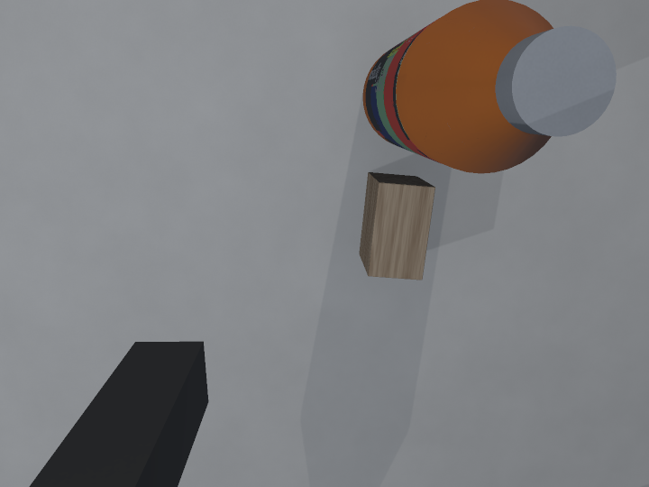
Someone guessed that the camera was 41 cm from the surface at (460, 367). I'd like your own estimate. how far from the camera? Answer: 40 cm
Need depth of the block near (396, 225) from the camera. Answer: 32 cm
